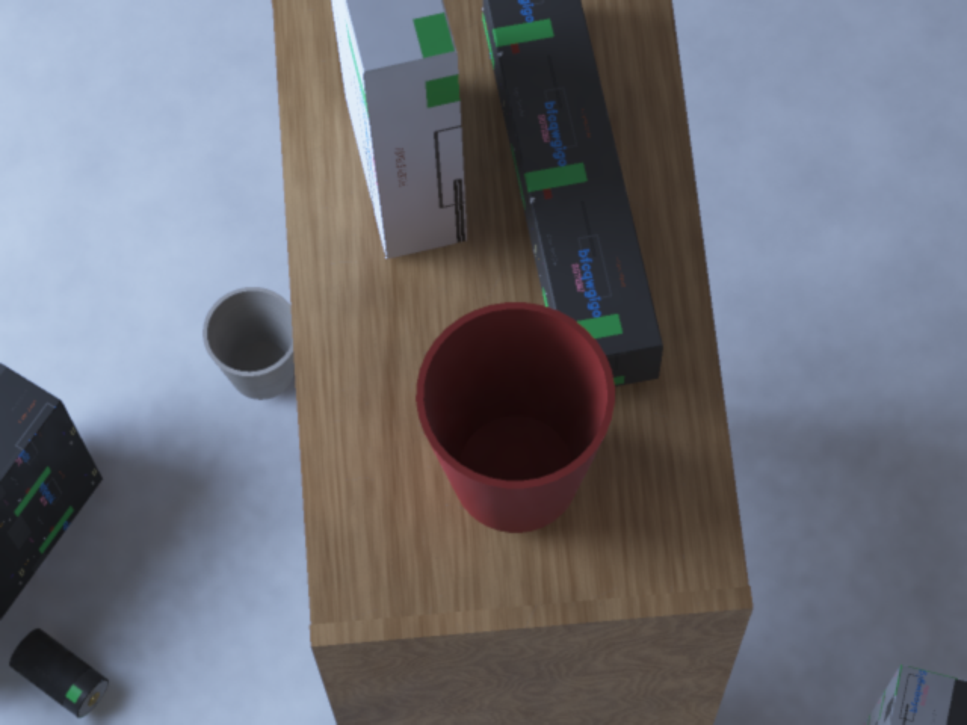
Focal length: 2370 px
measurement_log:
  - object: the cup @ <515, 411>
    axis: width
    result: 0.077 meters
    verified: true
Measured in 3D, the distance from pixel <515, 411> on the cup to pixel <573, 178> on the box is 0.104 meters.
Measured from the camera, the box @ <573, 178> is 1.025 meters away.
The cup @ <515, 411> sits 1.02 meters from the camera.
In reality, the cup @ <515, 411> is 0.077 meters wide.
